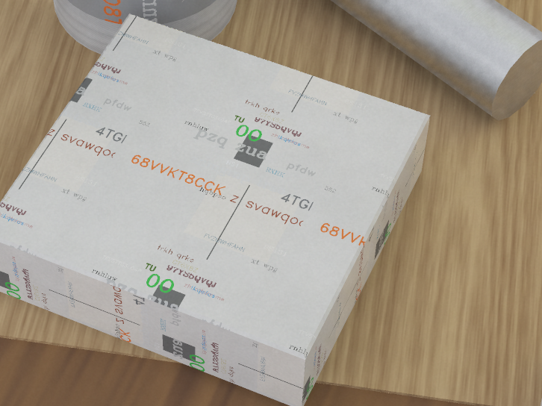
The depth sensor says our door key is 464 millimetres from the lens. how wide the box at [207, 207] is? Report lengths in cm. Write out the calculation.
Distance from the camera ≈ 42.5 cm
Edge pixels: (45, 136), (373, 265)
Size in pixels = √((373 - 45)² + (265 - 136)²) = 352 px
Focal length ≈ 1640 px
Actual size = distance from the camera · size in pixels / focal length = 42.5 · 352 / 1640 = 9.1 cm
